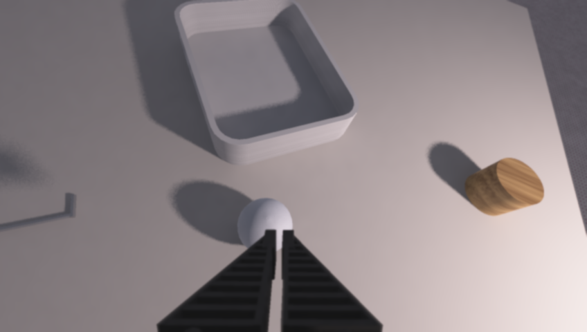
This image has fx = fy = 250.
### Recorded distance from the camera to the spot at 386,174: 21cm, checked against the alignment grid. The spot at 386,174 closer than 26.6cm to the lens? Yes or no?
yes

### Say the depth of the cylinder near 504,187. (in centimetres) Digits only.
18.5

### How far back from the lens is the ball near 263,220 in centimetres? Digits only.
14.1

